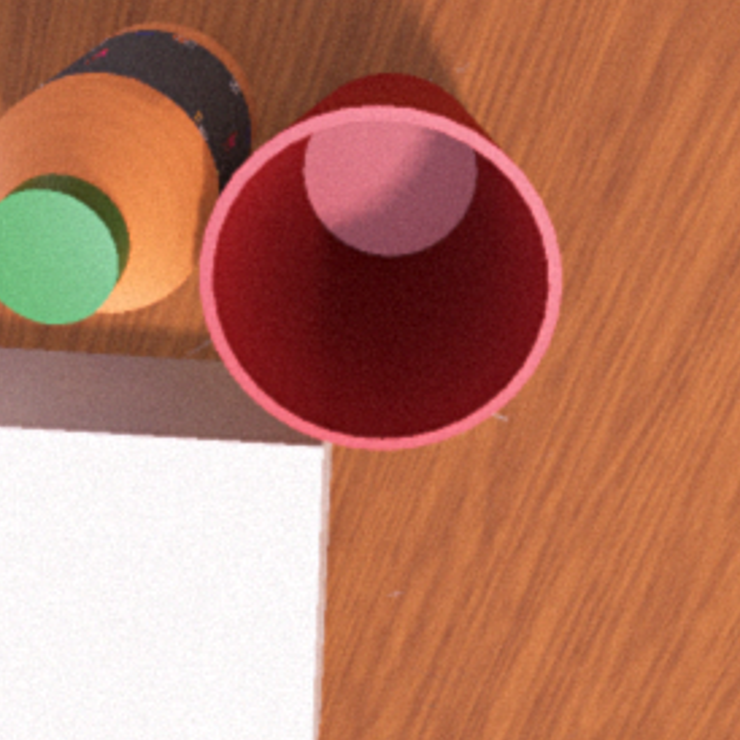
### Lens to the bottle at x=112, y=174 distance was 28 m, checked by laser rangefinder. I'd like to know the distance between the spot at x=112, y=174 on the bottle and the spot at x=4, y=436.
About 12.3 centimetres

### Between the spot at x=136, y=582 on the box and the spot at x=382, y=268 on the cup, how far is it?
About 12.7 centimetres

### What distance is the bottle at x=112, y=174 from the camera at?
Roughly 27.9 centimetres. The 28 m figure must have the wrong number or unit.

